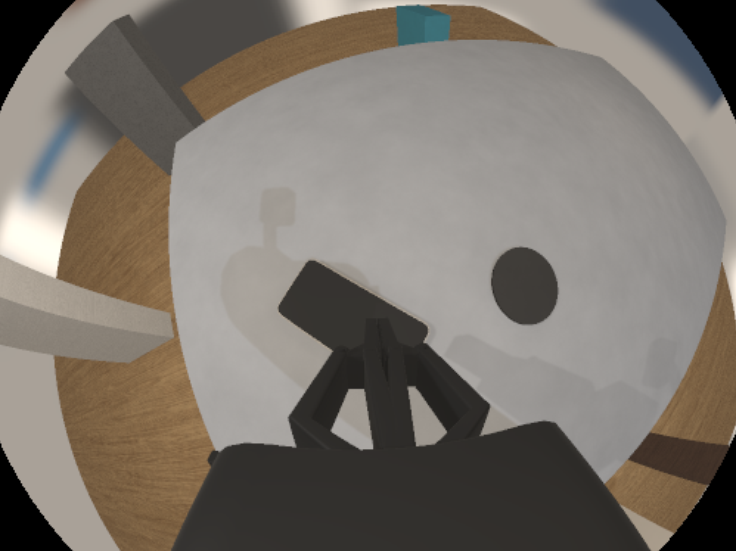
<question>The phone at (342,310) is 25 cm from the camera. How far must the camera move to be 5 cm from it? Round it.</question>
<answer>20 cm</answer>
